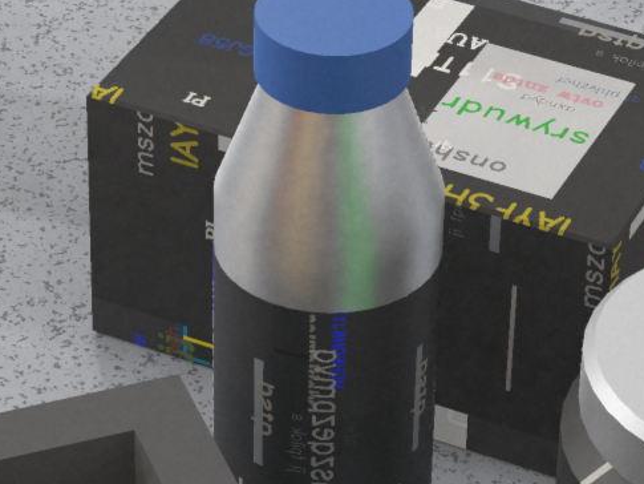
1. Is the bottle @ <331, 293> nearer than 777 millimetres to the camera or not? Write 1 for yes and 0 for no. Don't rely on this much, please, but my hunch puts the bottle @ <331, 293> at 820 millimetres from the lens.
1
